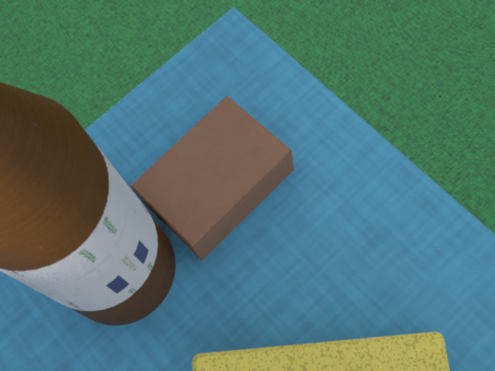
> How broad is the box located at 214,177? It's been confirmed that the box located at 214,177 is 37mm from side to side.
37mm
